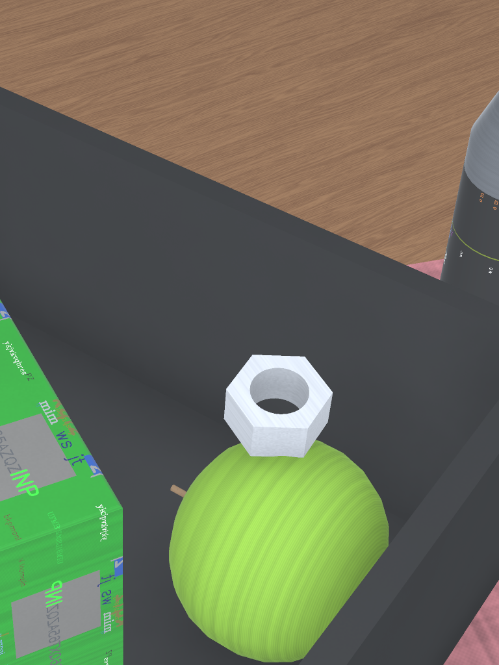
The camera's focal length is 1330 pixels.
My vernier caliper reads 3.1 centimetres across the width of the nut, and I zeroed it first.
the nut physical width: 3.1 centimetres
